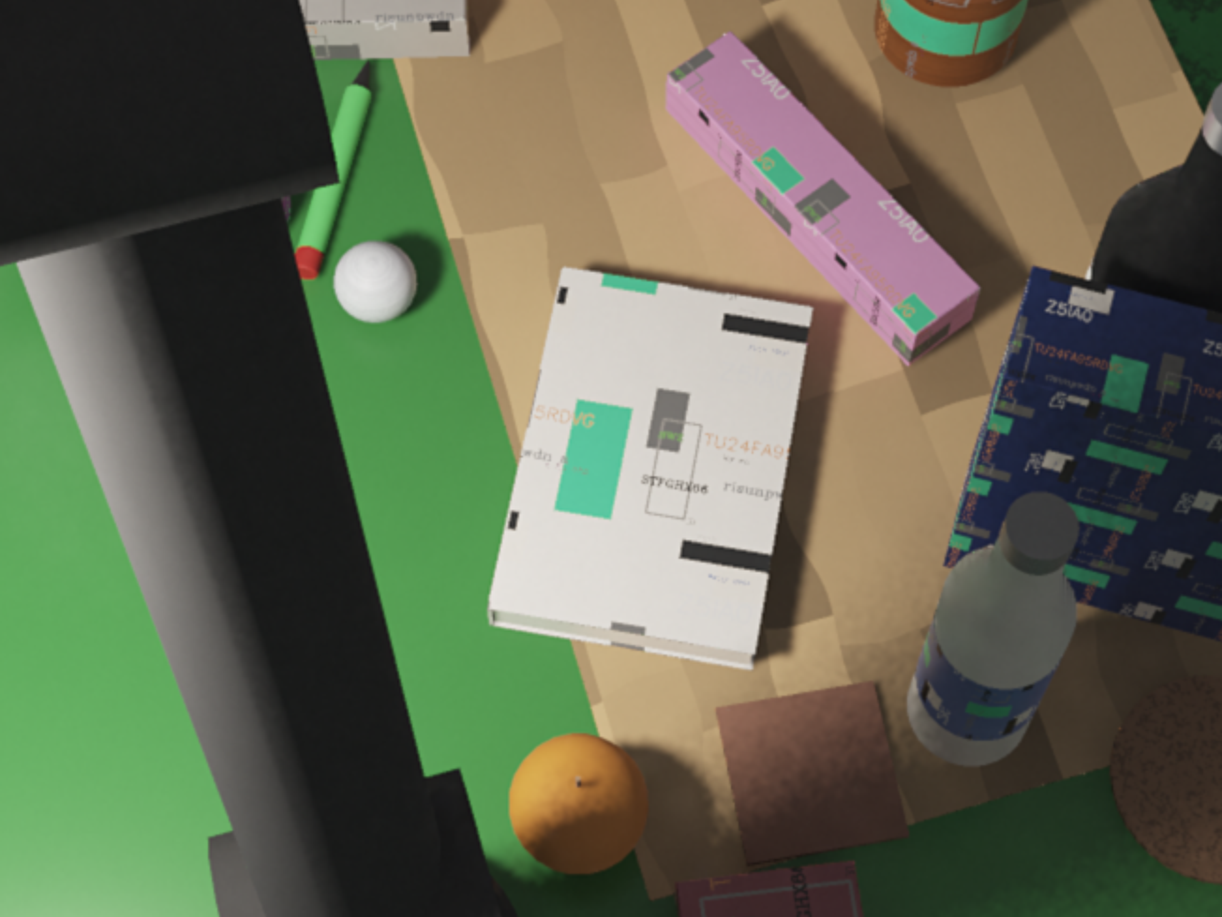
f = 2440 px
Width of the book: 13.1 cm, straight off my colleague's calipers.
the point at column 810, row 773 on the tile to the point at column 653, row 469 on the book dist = 17 cm
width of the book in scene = 13.1 cm
